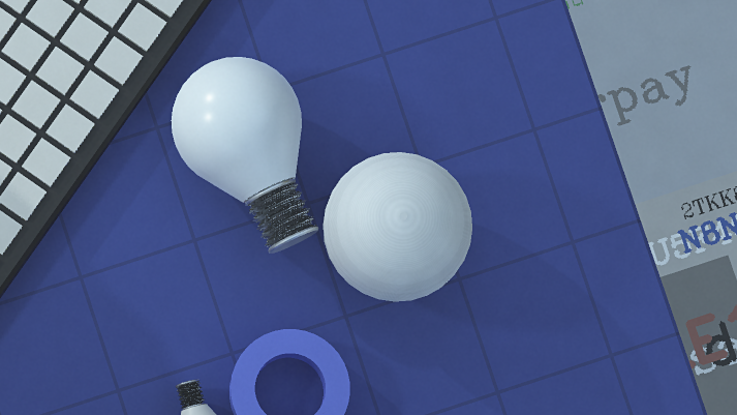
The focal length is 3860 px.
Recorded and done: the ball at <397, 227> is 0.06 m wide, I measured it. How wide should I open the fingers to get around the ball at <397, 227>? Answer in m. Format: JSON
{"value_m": 0.06}
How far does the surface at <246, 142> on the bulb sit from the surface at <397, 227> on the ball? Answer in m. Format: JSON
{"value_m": 0.07}
